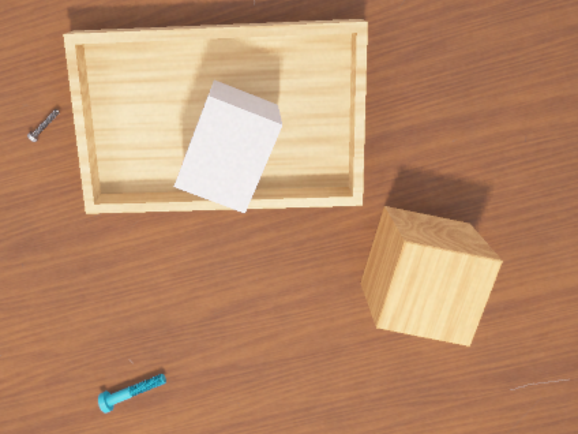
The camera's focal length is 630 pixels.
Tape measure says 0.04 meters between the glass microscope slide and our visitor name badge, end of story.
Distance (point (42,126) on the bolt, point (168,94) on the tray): 0.09 meters.
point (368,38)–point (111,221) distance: 0.21 meters.
